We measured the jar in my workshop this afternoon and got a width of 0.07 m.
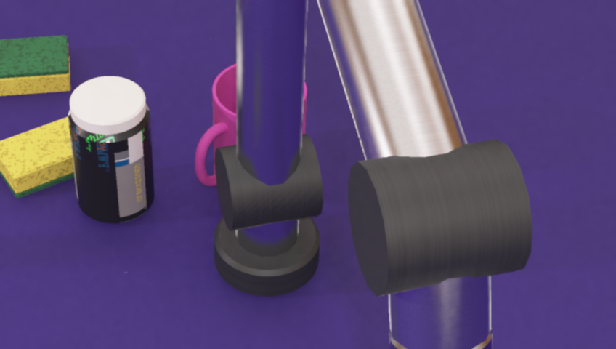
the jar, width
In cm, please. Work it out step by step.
Physical span ≈ 7.0 cm (your figure)
No estimate is needed, so the answer is 7.0 cm.
